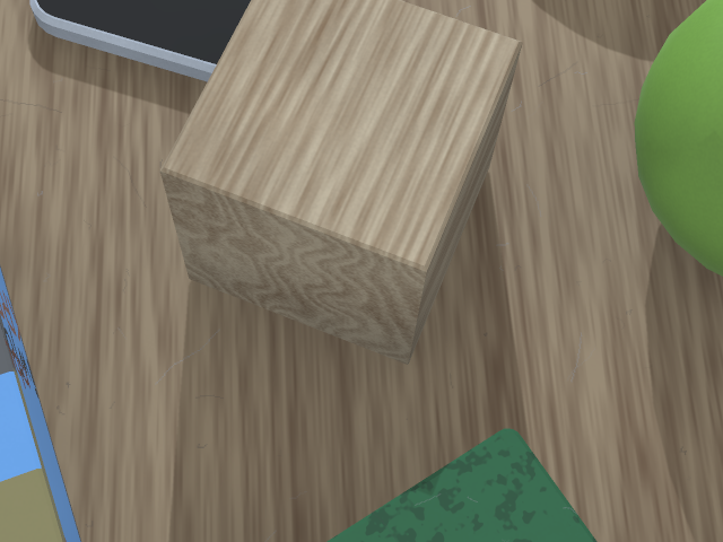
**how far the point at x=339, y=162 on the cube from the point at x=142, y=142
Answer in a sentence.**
The 3D distance between the point at x=339, y=162 on the cube and the point at x=142, y=142 comes to 8.4 cm.

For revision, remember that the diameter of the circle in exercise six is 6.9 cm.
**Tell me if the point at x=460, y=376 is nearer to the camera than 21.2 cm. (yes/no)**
No.

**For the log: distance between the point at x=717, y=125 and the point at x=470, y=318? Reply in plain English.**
Straight-line distance, the point at x=717, y=125 to the point at x=470, y=318: 7.5 cm.

